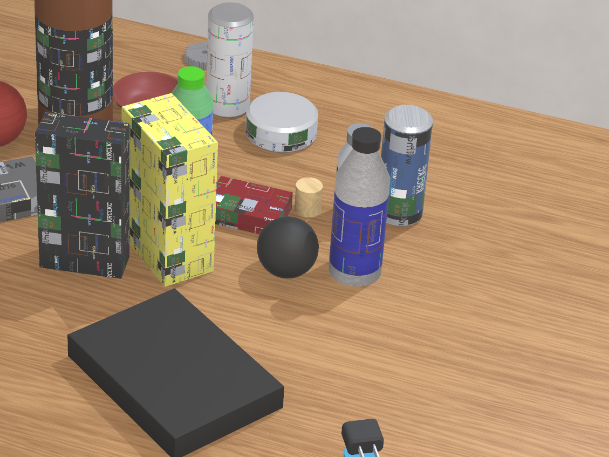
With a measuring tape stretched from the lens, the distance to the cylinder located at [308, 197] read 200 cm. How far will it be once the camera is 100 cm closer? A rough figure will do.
100 cm
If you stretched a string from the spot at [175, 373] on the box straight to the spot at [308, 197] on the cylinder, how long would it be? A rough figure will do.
~30 cm
